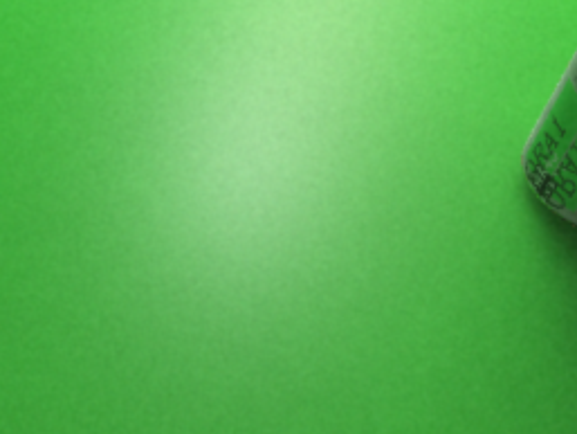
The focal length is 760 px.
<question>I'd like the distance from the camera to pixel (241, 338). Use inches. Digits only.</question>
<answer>10</answer>
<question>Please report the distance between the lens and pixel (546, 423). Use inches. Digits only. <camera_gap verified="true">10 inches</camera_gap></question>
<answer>10</answer>
